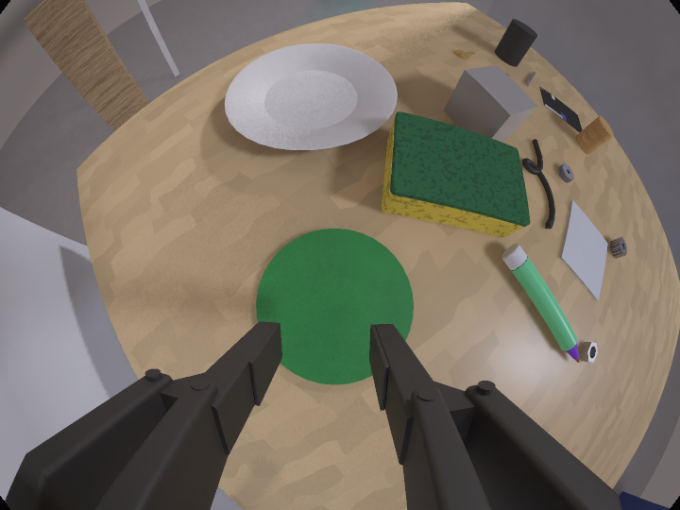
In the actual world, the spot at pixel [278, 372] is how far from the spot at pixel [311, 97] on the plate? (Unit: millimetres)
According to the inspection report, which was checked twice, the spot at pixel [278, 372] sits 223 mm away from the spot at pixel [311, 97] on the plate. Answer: 223
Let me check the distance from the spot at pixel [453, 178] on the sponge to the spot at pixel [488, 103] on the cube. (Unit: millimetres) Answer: 86
